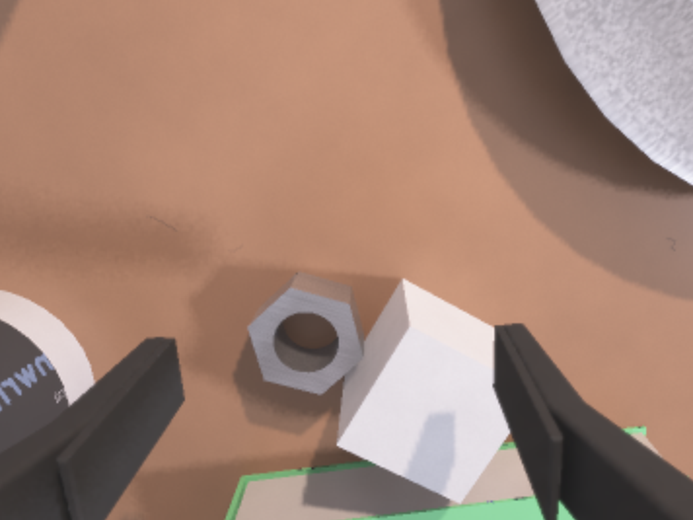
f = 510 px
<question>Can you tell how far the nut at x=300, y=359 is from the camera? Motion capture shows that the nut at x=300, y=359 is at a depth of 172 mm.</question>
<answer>172 mm</answer>
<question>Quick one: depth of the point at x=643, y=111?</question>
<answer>~132 mm</answer>
